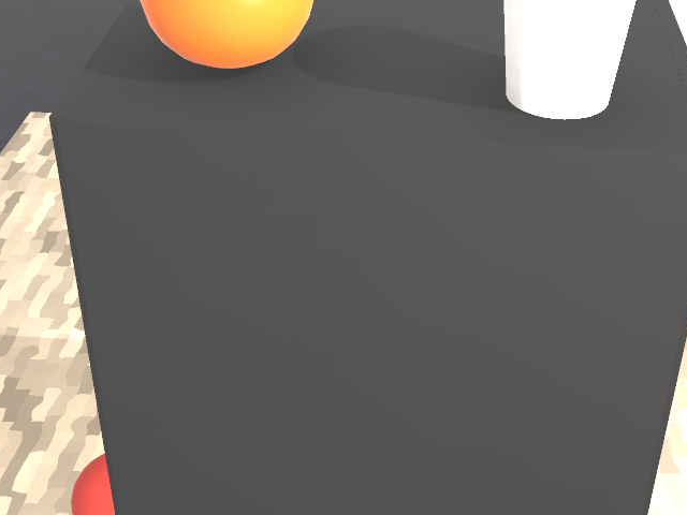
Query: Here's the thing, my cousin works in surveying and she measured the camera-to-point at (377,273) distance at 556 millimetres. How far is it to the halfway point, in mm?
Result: 278 millimetres
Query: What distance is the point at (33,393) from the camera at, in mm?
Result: 1165 millimetres
